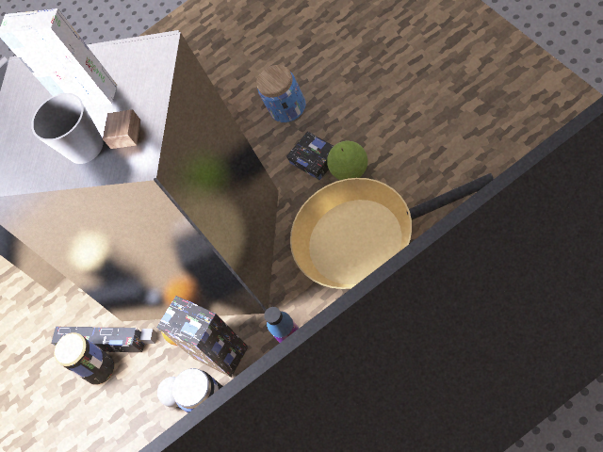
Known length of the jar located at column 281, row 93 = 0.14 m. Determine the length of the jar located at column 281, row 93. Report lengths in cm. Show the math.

True span ≈ 14.0 cm (from the question)
Answer: 14.0 cm
